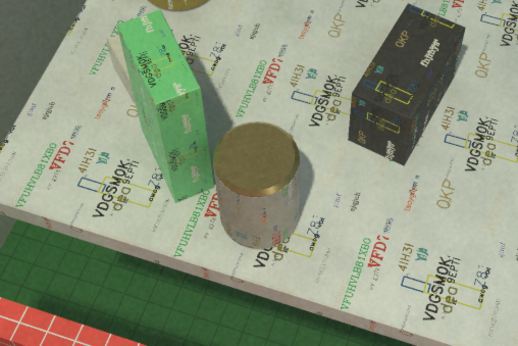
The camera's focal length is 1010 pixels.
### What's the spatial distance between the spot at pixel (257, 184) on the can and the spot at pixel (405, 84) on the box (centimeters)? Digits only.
18

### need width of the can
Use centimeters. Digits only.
7.1

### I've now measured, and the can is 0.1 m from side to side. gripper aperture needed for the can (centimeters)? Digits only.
10

